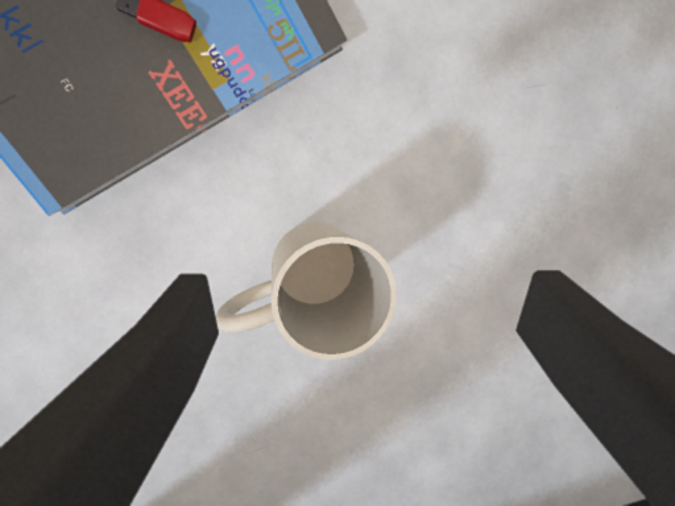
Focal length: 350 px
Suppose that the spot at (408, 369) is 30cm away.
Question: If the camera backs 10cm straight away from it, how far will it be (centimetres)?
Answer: 40cm

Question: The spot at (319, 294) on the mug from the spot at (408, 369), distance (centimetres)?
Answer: ~10.4cm

